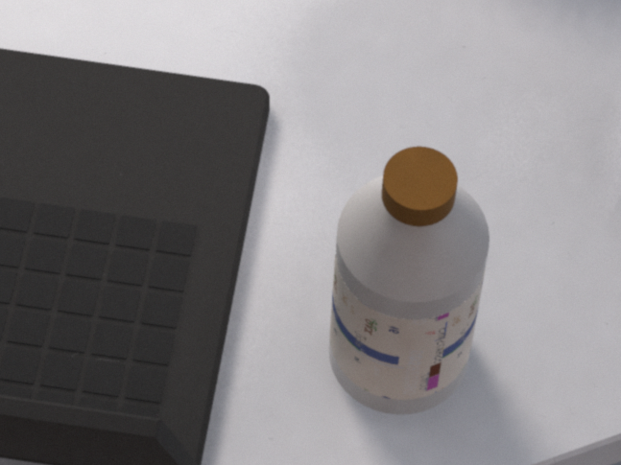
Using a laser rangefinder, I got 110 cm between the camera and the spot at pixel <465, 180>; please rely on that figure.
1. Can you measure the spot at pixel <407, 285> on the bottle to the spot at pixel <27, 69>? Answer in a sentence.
I get 25.3 cm.
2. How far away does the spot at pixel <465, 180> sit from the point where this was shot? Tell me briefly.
110 cm, as you mentioned.
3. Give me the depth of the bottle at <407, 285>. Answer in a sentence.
That's 94.9 cm.
